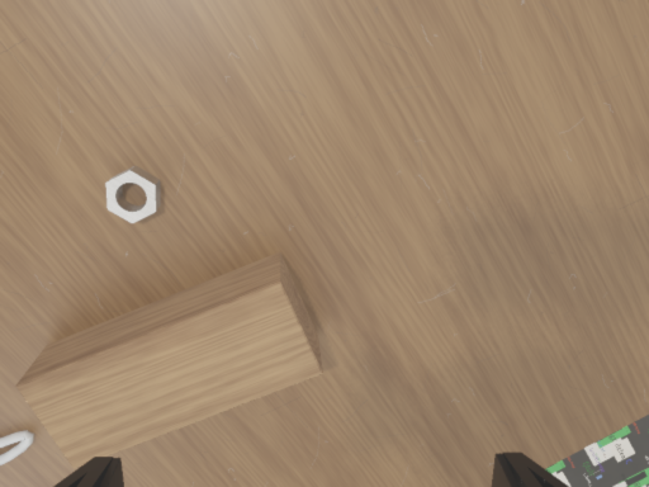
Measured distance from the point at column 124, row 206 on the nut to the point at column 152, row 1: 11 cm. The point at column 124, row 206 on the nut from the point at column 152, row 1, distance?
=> 11 cm
